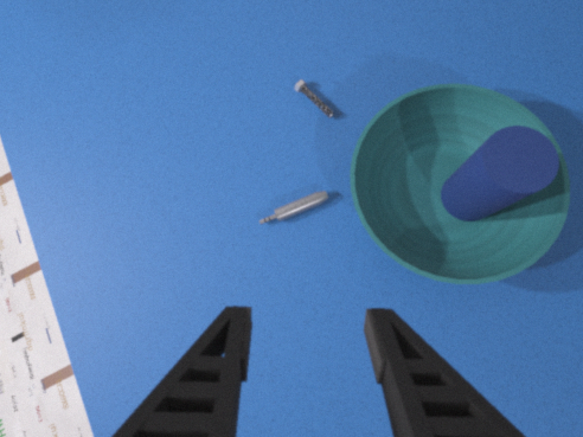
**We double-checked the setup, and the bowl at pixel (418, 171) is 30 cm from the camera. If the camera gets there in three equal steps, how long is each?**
10 cm

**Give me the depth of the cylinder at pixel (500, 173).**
21 cm

